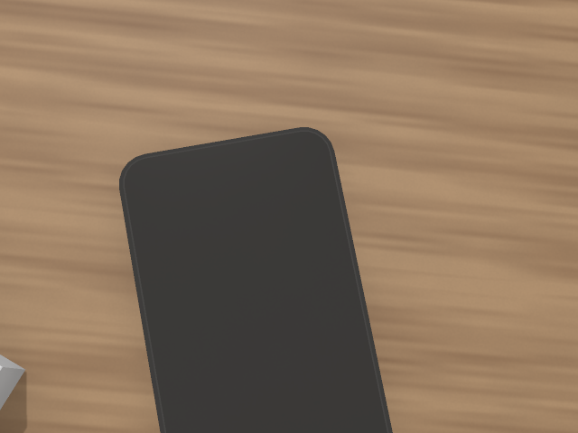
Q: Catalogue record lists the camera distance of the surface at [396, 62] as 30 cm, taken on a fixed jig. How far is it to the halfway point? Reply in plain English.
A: Going by the figure you gave, it's 15 cm.
